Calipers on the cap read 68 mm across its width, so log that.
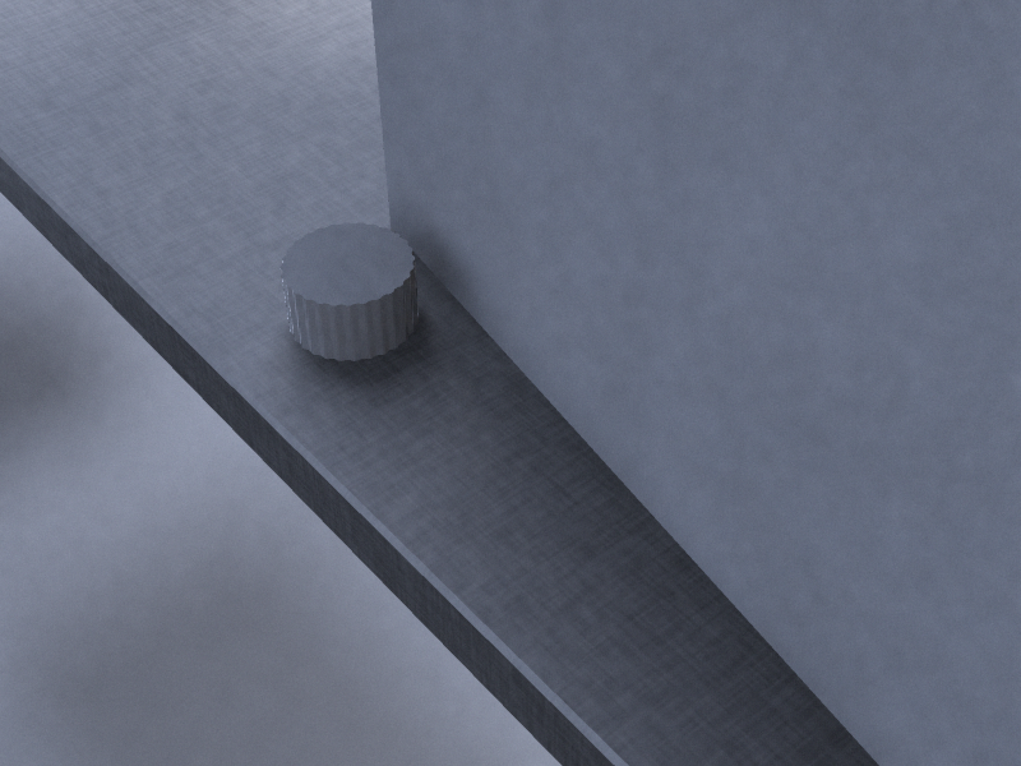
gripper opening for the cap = 68 mm.
